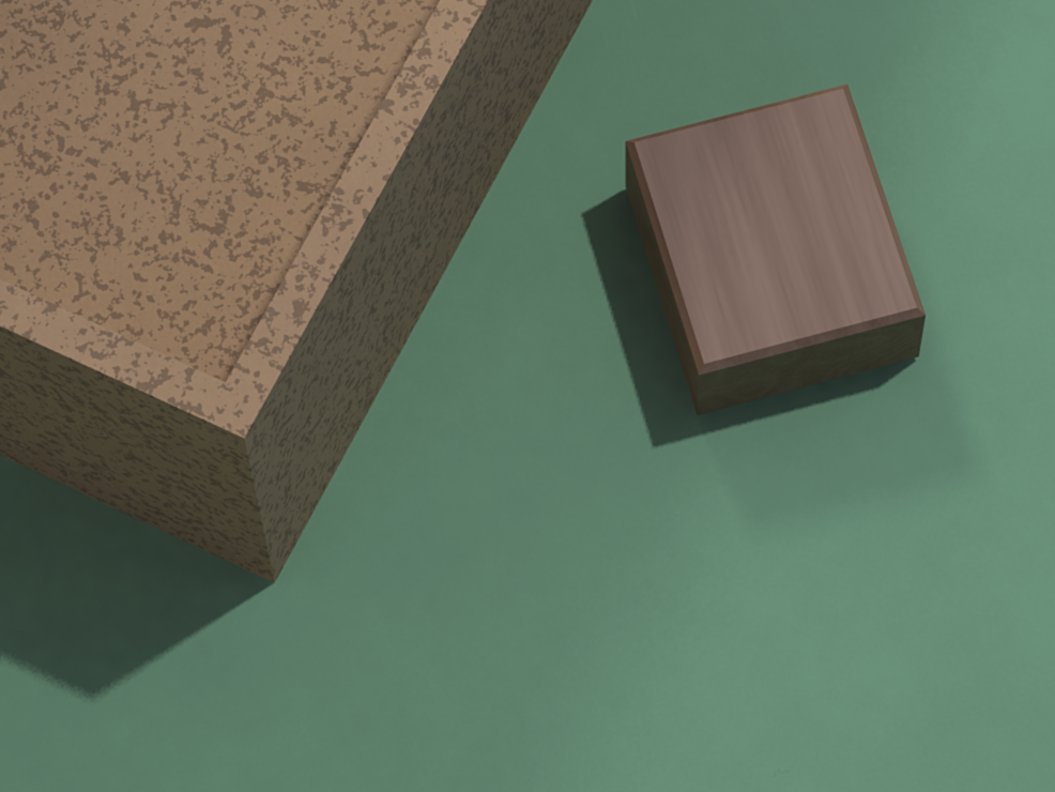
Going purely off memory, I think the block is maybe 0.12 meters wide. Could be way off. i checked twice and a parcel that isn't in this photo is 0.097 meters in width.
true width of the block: 0.047 meters
